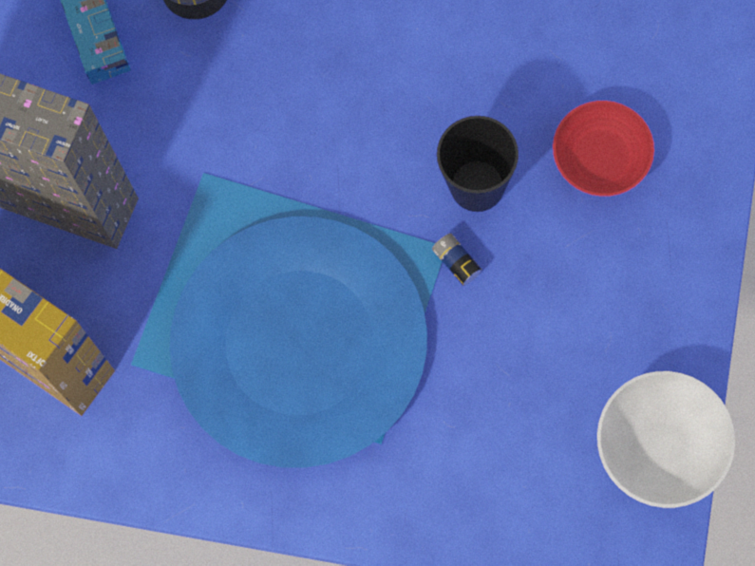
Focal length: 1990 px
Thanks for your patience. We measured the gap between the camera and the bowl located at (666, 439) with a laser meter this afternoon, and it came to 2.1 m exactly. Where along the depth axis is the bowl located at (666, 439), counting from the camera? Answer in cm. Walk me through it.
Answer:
Depth = 210.0 cm, as given
Answer: 210.0 cm
